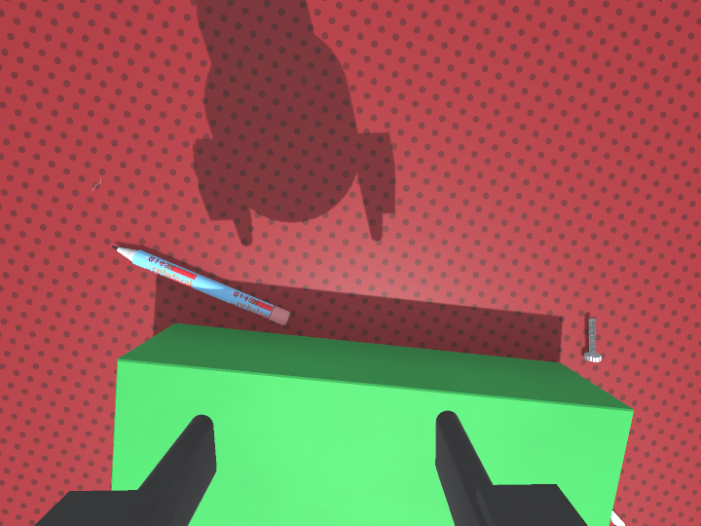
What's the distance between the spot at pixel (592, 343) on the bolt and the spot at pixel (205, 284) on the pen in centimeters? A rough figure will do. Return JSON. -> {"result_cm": 25}
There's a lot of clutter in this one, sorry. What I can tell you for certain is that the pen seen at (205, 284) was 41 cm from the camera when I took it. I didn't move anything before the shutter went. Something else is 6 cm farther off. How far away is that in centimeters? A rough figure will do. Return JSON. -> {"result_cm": 47}
